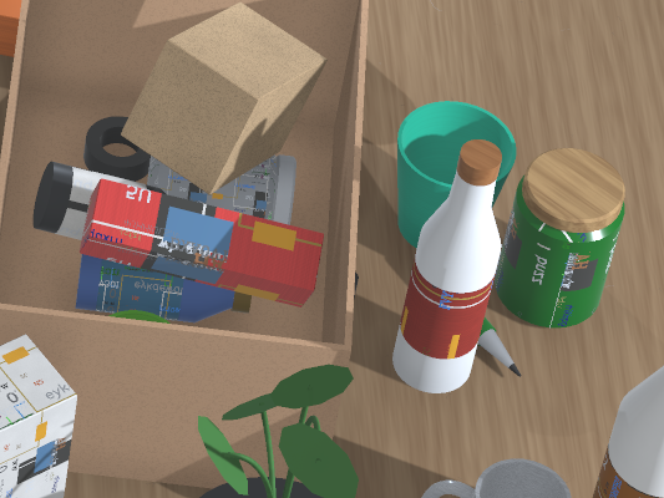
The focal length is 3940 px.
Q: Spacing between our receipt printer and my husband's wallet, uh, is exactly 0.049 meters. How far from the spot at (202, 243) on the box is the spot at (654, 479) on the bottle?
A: Straight line: 0.38 meters.
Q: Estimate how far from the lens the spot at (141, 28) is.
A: About 3.05 meters.
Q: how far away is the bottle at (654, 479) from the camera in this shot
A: About 2.71 meters from the camera.
